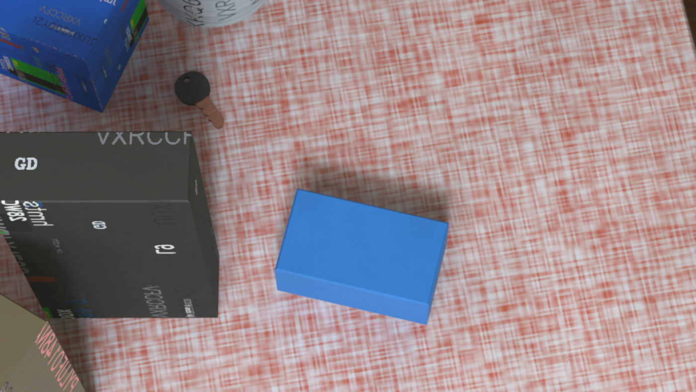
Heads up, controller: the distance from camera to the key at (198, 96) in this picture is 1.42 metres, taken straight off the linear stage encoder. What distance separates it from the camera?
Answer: 1.42 metres
